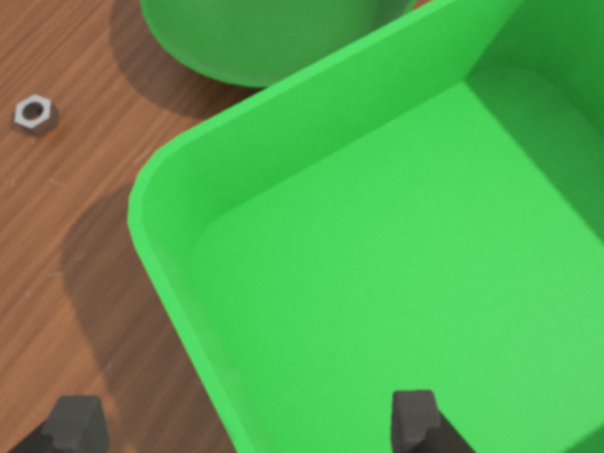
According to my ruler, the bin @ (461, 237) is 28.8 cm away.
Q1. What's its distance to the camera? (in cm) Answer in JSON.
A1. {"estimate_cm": 28.8}

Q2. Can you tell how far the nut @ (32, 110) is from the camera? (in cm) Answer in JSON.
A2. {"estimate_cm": 34}

